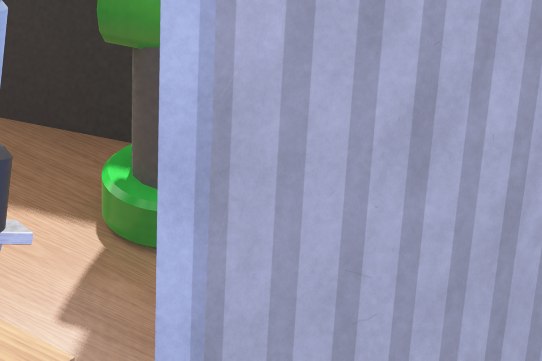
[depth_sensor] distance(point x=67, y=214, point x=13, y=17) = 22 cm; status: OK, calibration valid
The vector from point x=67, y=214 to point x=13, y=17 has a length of 22 cm.
